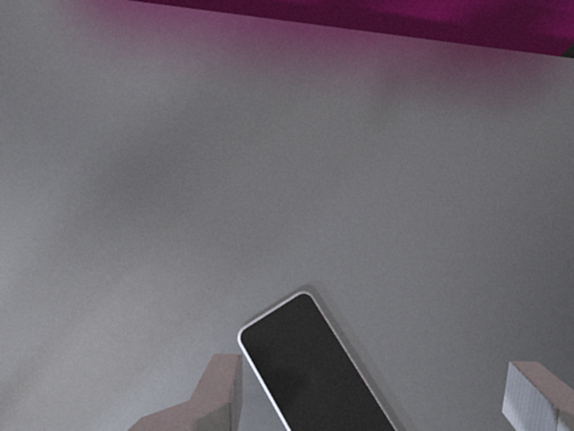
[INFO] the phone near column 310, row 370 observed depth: 29.4 cm
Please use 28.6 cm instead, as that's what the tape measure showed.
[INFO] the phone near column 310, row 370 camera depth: 28.6 cm
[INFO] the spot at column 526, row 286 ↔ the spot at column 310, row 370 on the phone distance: 20 cm
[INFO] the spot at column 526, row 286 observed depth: 33.2 cm
